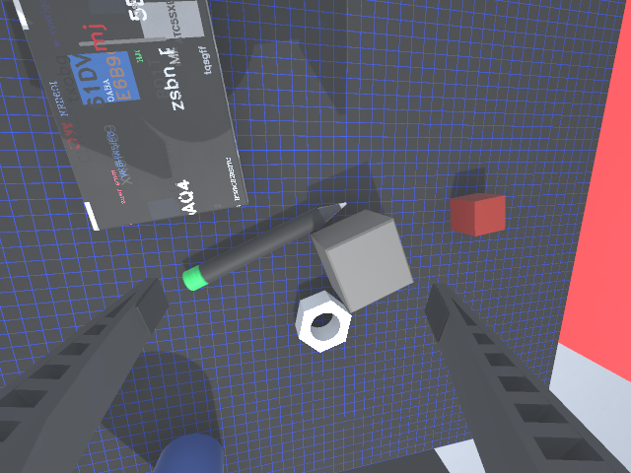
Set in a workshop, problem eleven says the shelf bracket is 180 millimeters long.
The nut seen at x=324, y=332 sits 231 millimeters from the camera.
